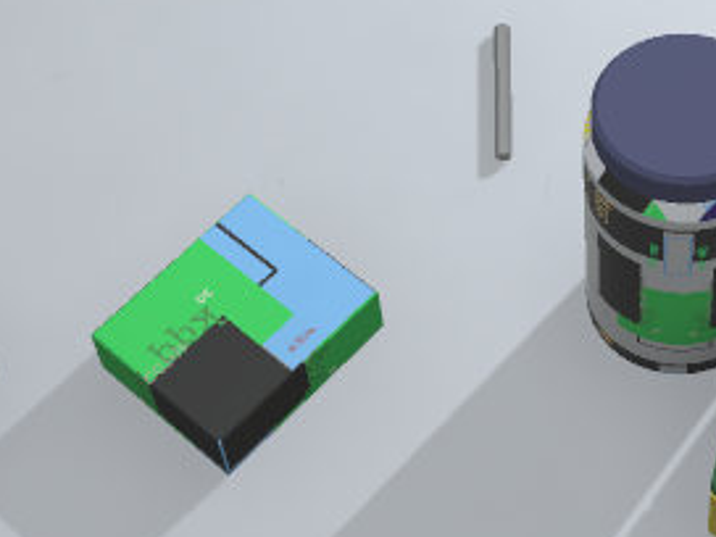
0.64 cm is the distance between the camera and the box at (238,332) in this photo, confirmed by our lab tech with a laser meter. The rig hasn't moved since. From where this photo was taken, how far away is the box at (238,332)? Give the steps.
0.64 cm can't be right, so I'll go by the picture.
Actual size ≈ 8.6 cm
Edges: (155, 409), (320, 250)
Apparent size = sqrt((320 - 155)^2 + (409 - 250)^2) = 229 px
Focal length ≈ 2150 px
Distance = focal length * actual size / apparent size = 2150 * 8.6 / 229 = 80.7 cm
